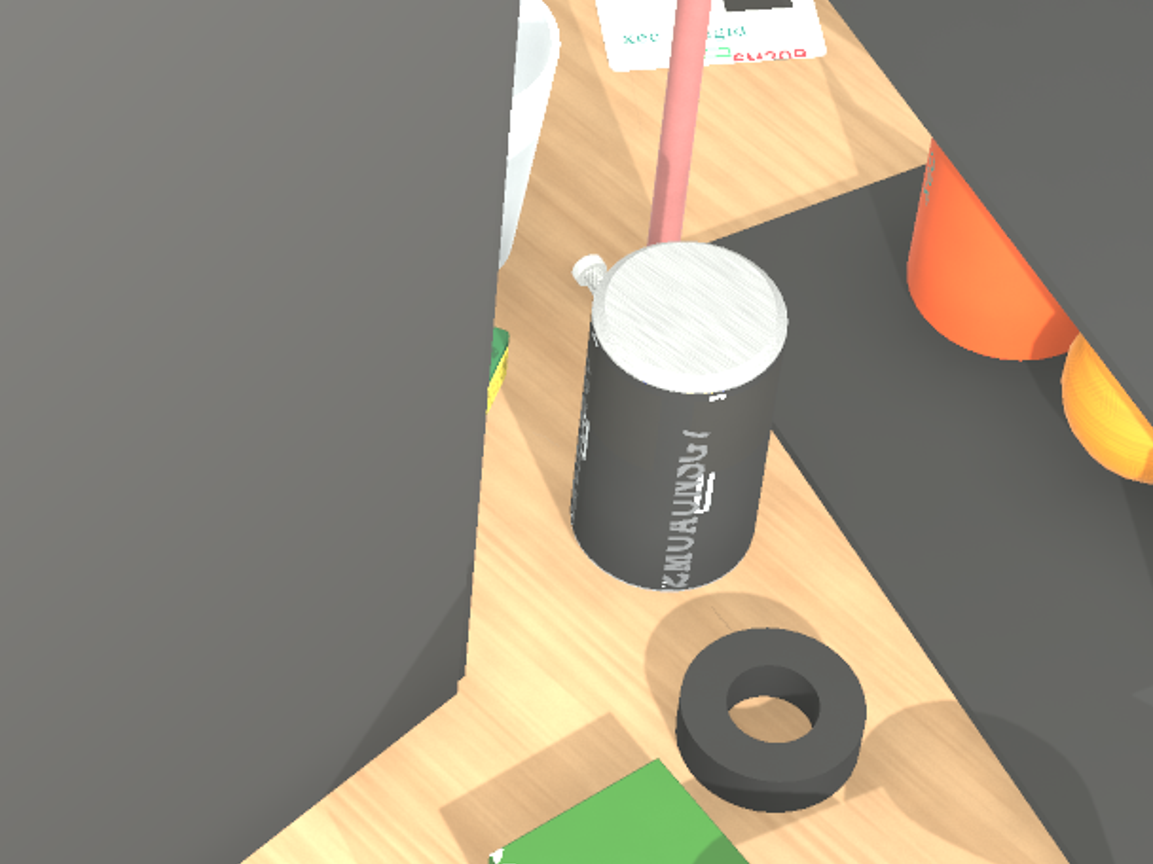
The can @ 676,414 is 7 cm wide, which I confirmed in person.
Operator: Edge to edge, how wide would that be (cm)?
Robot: 7 cm.
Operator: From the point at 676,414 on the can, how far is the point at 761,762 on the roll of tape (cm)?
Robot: Approx. 14 cm.
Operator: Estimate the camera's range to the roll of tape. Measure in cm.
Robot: Approx. 162 cm.
